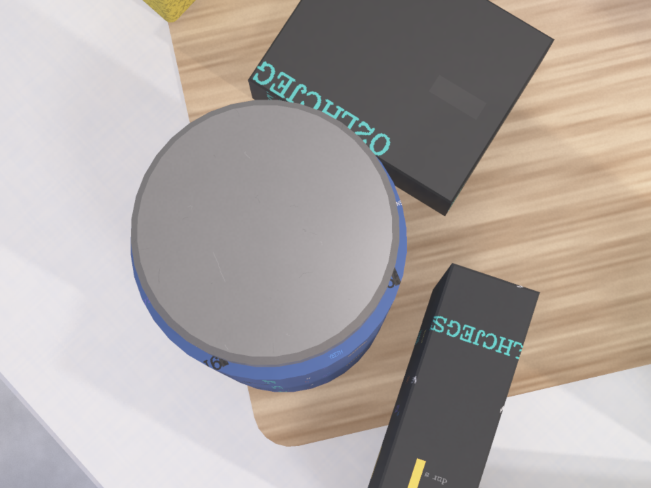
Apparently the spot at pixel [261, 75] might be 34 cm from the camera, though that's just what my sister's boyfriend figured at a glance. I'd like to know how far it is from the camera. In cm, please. It's about 43.9 cm away.
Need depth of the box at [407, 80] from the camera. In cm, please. Roughly 43.9 cm from the viewpoint.
